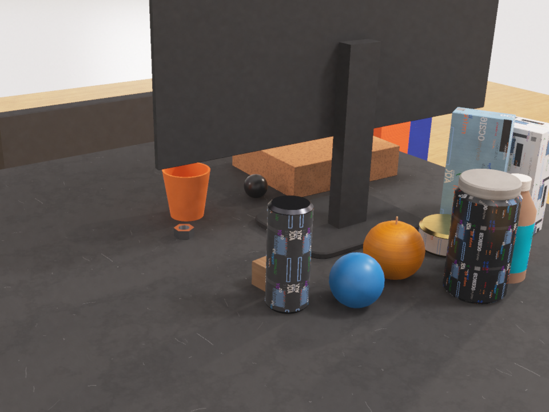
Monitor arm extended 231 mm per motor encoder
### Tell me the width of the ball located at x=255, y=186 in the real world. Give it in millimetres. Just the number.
38

